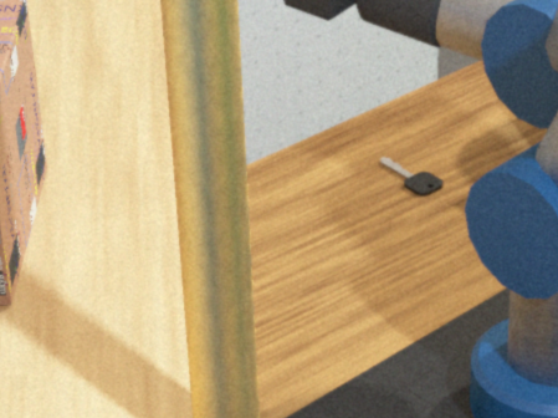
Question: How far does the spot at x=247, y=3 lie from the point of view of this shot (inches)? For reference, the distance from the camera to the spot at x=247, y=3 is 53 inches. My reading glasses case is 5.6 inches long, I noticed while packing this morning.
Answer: 53 inches.

